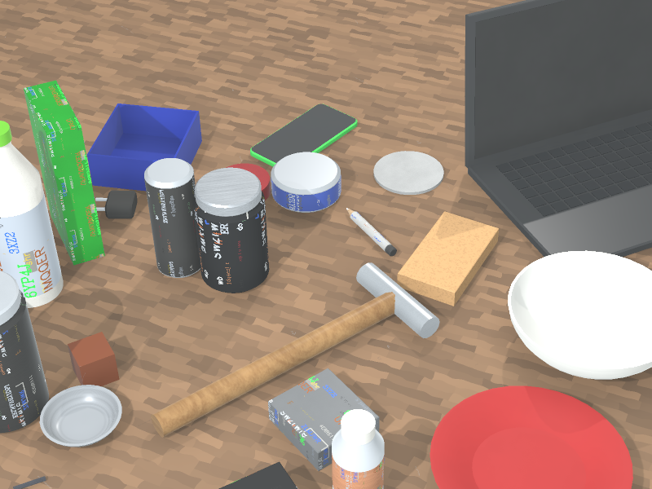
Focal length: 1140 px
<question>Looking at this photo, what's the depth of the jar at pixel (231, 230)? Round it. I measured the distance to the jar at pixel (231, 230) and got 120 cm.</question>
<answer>120 cm</answer>
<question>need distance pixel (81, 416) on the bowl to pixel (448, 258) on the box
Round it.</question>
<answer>roughly 43 cm</answer>
